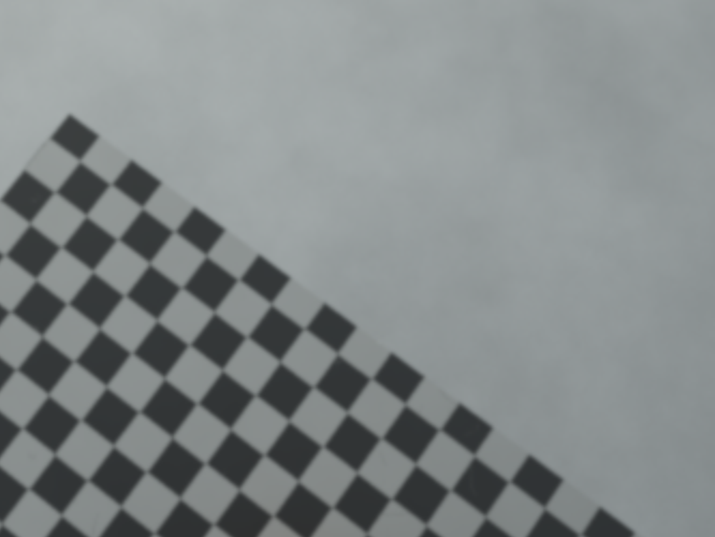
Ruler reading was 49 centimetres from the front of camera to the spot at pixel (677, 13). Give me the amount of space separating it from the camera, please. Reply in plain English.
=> The stated value is 49 centimetres.
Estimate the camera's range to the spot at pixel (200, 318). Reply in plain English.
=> 44.7 centimetres.
